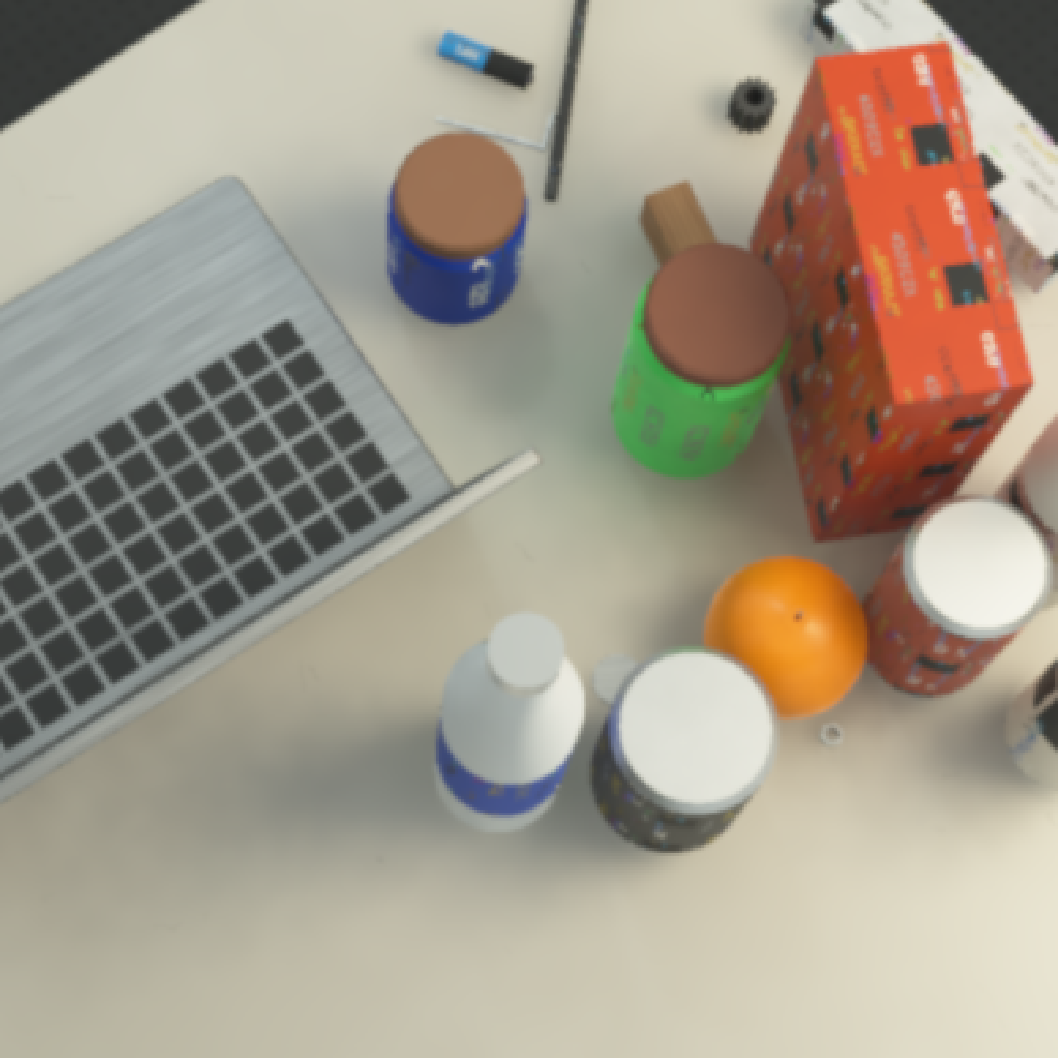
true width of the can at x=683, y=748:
2.8 inches
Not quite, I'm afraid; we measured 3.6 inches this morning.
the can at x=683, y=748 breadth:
3.6 inches
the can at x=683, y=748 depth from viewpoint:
57.1 inches
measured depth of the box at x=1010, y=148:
66.6 inches
